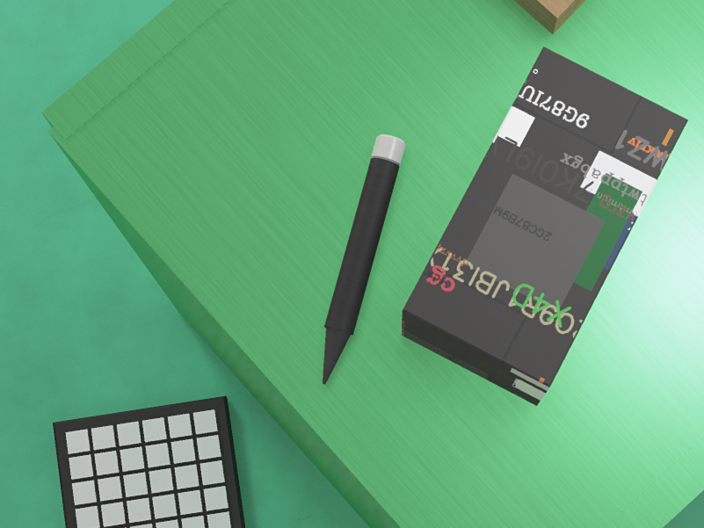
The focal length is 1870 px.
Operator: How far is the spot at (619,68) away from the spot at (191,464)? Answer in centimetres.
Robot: I get 60.5 centimetres.
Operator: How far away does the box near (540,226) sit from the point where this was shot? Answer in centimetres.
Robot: Close to 79.2 centimetres.
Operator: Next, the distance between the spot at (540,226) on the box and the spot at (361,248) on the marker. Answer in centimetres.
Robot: Close to 9.8 centimetres.
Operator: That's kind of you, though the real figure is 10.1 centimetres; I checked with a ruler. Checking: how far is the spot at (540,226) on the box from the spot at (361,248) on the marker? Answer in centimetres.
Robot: That's given as 10.1 centimetres.
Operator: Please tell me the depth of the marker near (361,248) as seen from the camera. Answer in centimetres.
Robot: The camera is 88.1 centimetres from the marker near (361,248).
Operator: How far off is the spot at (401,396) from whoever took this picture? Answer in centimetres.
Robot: 88.2 centimetres from the camera.
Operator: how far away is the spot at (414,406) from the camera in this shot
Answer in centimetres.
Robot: The depth is 88.1 centimetres.
